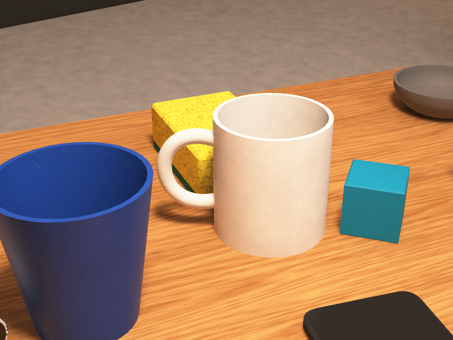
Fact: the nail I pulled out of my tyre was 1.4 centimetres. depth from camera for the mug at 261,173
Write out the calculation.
Physical size: about 11.0 cm
Edge pixels: (156, 166), (329, 179)
Size in the image = sqrt((329 - 156)^2 + (179 - 166)^2) = 173 px
Focal length: about 670 px
Distance = focal length * physical size / size in the image = 670 * 11.0 / 173 = 42.6 cm
